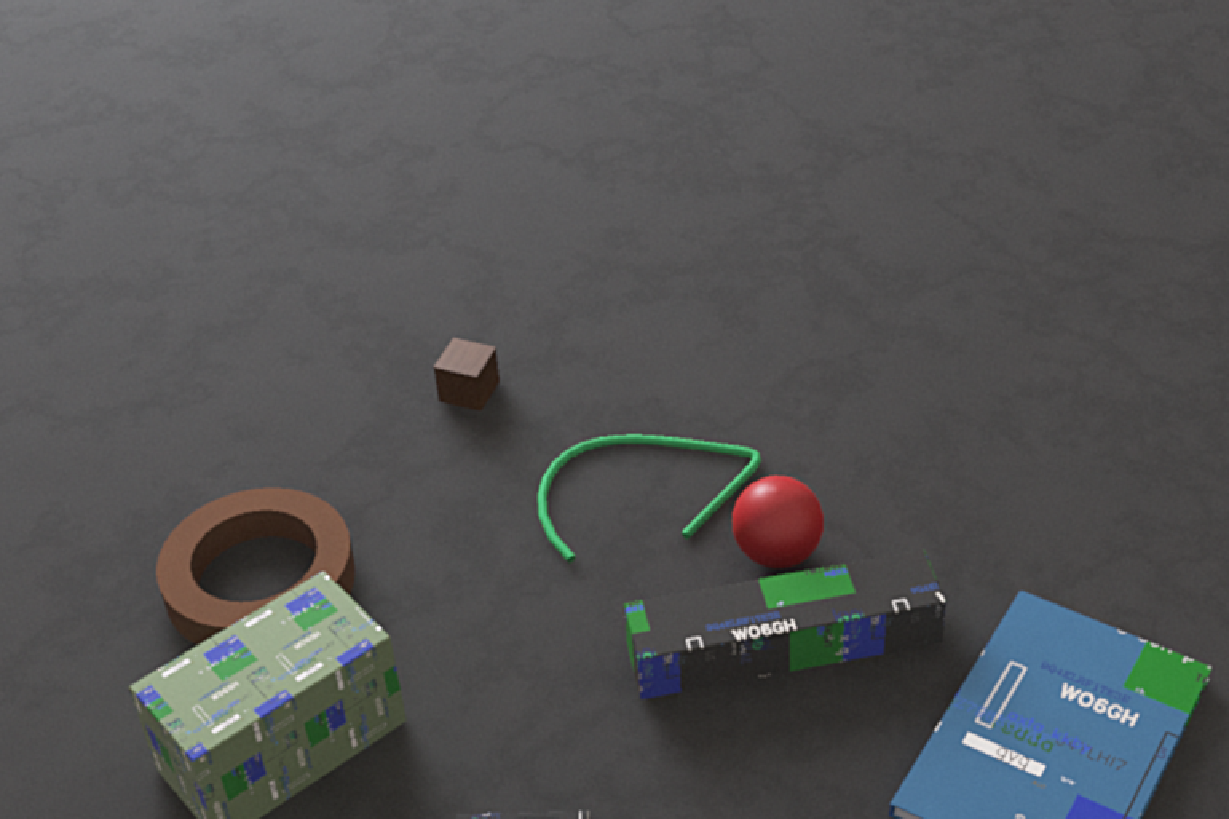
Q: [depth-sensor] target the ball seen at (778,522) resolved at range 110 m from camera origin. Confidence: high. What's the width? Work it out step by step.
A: 110 m can't be right, so I'll go by the picture.
Distance from the camera ~ 113.5 cm
Endpoints: (733, 522), (822, 522)
Size in the image = 822 - 733 = 89 px
Focal length ~ 1870 px
True size = distance from the camera * size in the image / focal length = 113.5 * 89 / 1870 = 5.4 cm
